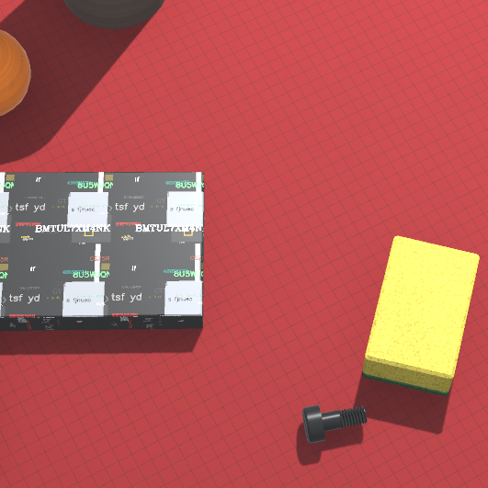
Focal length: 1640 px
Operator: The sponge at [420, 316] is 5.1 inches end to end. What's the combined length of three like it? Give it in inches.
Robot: 15.3 inches
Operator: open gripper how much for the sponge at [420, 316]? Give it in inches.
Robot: About 3.1 inches
